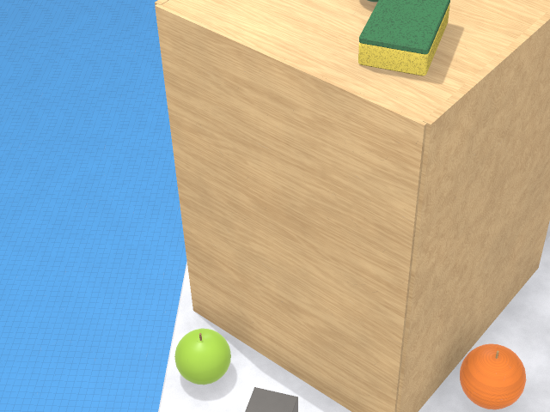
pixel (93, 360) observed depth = 1912 millimetres
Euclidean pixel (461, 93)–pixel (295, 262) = 274 millimetres
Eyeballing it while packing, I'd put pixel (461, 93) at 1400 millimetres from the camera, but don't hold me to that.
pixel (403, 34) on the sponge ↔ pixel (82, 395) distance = 1288 millimetres
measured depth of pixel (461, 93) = 751 millimetres
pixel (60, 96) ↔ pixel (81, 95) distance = 56 millimetres
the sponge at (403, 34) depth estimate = 767 millimetres
